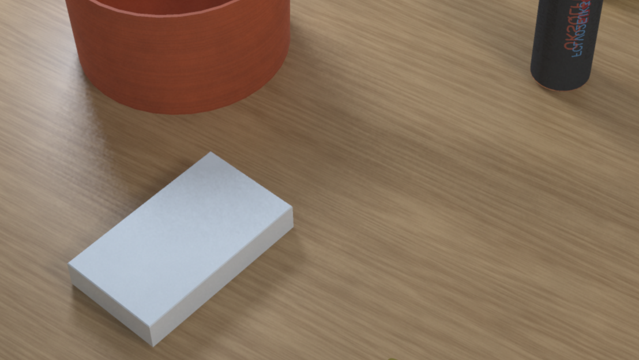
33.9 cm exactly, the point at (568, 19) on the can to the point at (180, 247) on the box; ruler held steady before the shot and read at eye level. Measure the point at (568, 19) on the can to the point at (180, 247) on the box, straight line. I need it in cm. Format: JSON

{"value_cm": 33.9}

